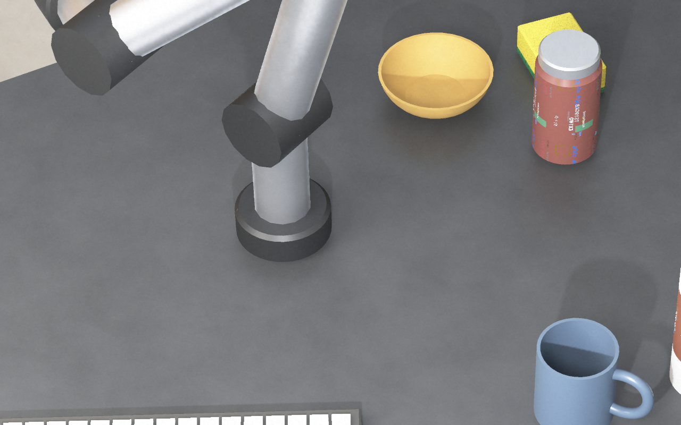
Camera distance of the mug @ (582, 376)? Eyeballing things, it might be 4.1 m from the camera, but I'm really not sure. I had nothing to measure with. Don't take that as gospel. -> 2.2 m.
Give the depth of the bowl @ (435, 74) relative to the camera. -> 2.48 m.
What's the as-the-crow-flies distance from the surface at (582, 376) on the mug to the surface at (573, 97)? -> 0.28 m.
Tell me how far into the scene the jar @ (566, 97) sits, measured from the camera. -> 2.33 m.
